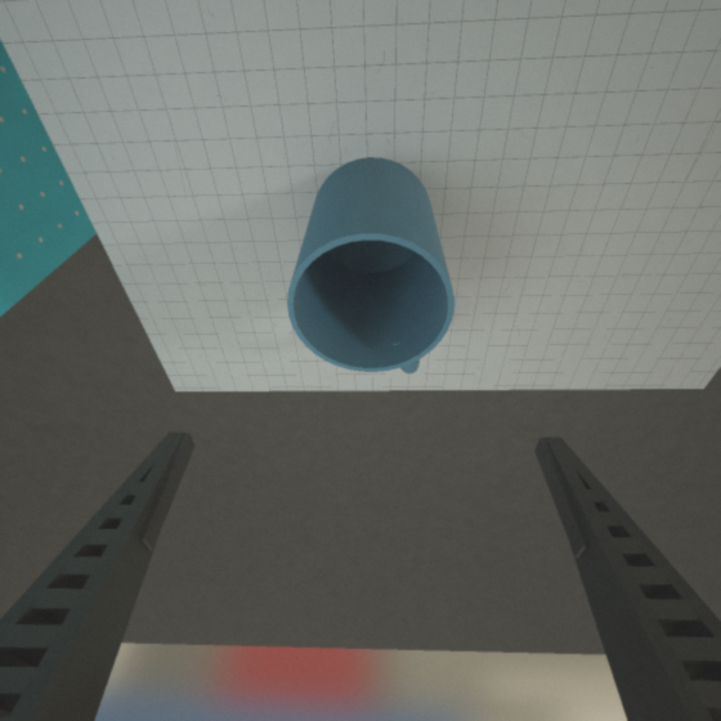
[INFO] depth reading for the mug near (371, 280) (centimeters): 30.2
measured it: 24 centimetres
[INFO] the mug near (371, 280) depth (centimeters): 24
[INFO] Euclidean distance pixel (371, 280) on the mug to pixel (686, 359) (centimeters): 23.6
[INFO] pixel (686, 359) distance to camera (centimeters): 29
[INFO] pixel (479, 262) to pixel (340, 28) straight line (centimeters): 13.4
